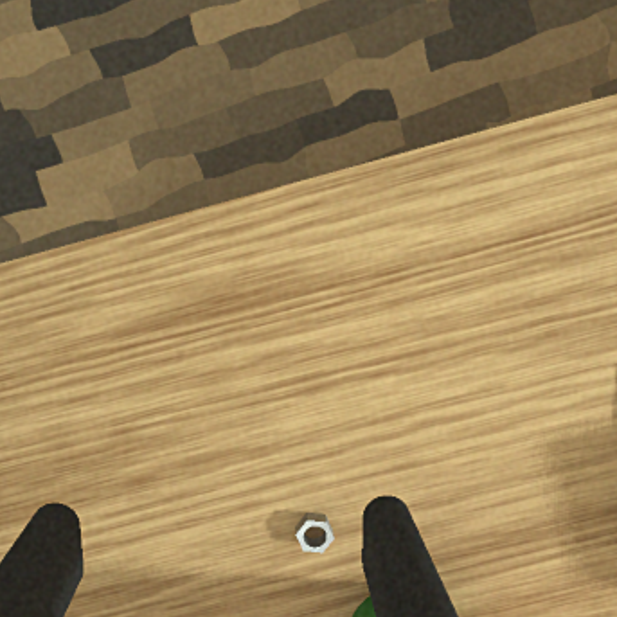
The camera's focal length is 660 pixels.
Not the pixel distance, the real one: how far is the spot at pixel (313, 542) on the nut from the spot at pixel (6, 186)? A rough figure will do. 93cm
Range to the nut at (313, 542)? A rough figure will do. 25cm
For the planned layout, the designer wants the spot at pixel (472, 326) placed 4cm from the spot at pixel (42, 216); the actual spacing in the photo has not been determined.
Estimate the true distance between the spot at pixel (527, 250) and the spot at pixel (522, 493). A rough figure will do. 9cm
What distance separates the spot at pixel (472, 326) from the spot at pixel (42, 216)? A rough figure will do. 92cm
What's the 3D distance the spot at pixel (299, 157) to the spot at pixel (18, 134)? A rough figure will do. 43cm
